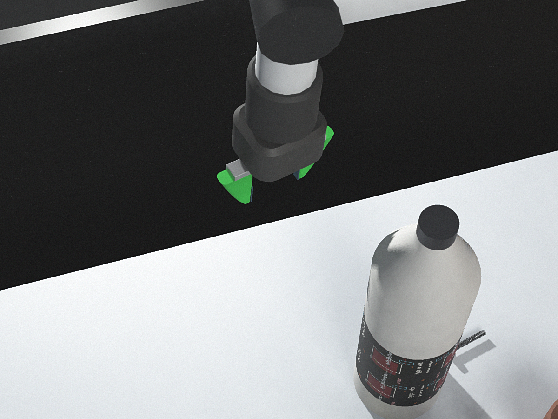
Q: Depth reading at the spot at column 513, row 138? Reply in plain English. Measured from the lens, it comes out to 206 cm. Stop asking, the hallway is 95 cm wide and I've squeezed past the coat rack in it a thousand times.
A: Relative to the camera, the spot at column 513, row 138 sits at a depth of 206 cm.
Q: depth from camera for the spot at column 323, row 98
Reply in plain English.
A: The z-distance from the camera to the spot at column 323, row 98 is 175 cm.
